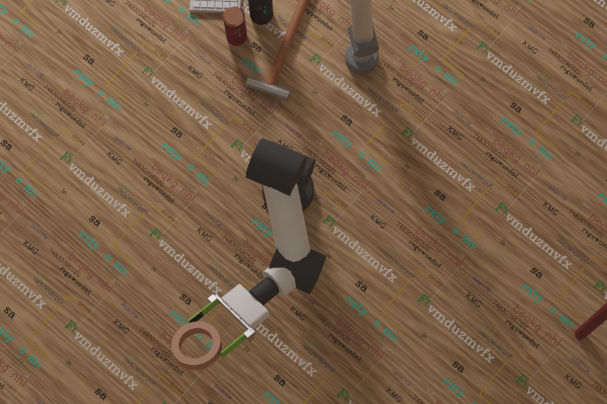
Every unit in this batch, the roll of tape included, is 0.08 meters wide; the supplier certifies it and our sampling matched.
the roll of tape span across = 0.08 meters
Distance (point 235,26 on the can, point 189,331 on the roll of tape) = 0.58 meters
